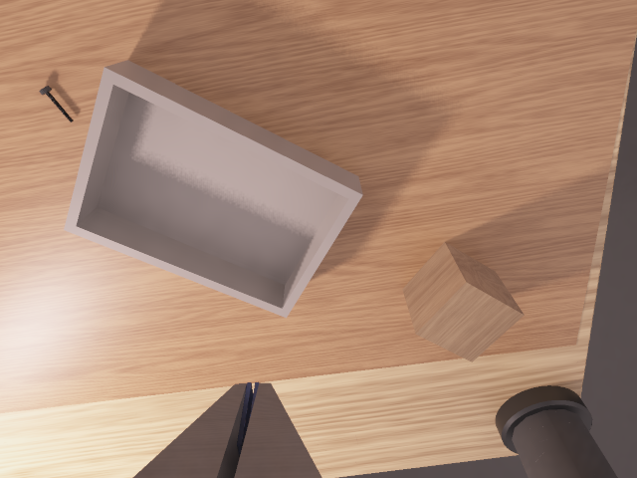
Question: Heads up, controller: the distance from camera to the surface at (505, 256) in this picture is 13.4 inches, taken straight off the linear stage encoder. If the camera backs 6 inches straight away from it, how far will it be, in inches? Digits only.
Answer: 19.4

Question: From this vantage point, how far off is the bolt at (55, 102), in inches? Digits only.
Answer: 10.8

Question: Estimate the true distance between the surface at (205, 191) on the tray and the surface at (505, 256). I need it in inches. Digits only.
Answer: 9.6

